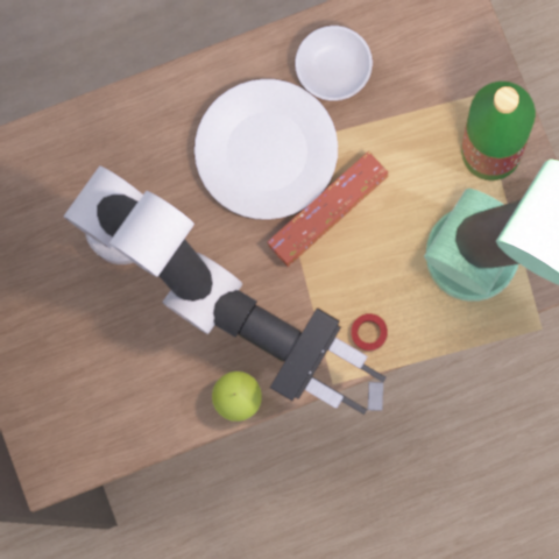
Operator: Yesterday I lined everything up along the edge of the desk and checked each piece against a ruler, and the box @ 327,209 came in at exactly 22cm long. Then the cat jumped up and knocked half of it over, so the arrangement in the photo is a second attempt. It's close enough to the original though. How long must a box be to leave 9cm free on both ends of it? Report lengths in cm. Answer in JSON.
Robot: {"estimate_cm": 40}
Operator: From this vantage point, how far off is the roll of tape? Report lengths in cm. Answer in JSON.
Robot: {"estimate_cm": 291}
